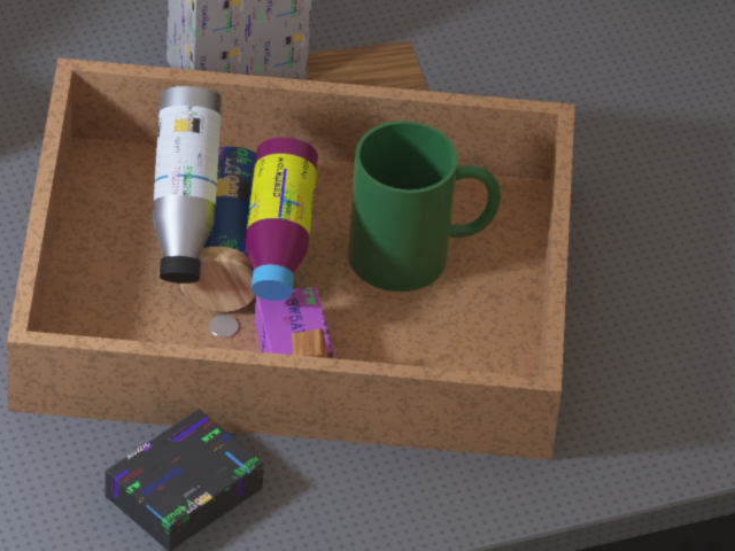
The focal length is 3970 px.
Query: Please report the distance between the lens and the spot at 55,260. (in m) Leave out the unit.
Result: 3.01
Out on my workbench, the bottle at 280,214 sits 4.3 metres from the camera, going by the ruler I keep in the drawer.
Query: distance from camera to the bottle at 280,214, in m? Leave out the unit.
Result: 4.3
